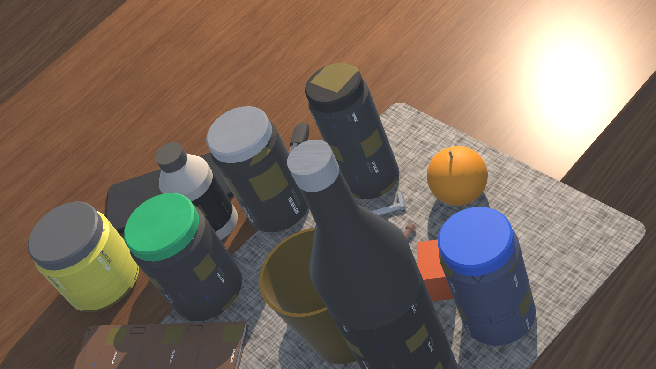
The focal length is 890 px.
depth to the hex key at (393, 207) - 0.911 m
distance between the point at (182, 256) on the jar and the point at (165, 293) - 0.06 m
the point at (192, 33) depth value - 1.228 m
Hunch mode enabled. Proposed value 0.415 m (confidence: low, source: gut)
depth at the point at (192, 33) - 1.228 m
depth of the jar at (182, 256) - 0.824 m
